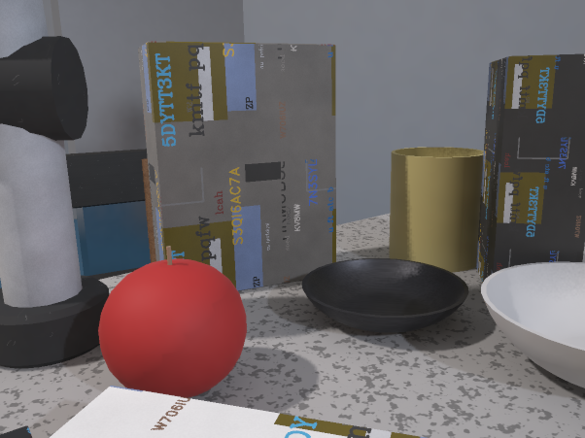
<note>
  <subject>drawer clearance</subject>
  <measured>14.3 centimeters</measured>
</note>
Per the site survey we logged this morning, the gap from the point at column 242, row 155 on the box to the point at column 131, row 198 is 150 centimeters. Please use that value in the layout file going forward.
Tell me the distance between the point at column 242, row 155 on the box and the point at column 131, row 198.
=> 150 centimeters
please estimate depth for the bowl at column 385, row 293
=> About 47 centimeters
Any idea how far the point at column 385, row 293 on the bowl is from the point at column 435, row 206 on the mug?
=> About 11.1 centimeters
